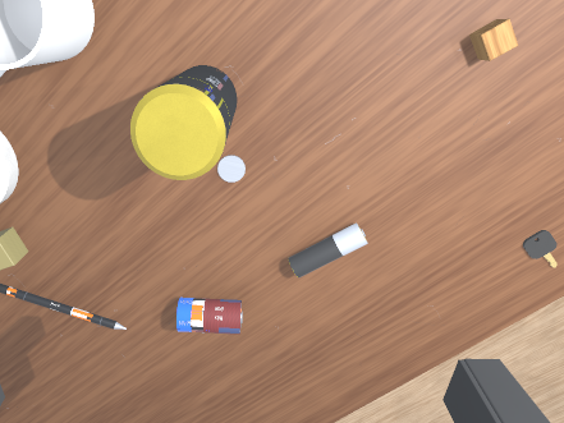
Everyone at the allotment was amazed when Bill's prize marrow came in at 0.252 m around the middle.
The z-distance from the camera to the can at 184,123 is 0.232 m.
